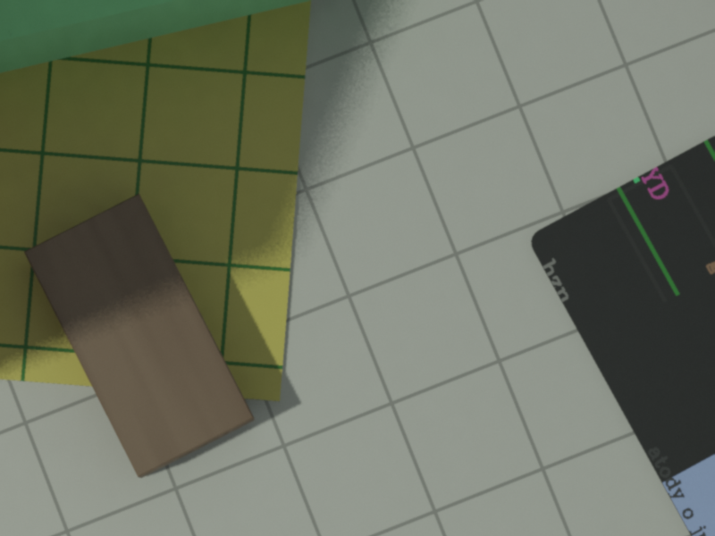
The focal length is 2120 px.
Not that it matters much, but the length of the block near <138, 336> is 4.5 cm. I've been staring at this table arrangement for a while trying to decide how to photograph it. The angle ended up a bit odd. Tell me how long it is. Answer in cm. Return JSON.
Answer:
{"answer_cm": 4.5}
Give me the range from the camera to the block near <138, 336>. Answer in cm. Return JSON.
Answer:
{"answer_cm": 37.2}
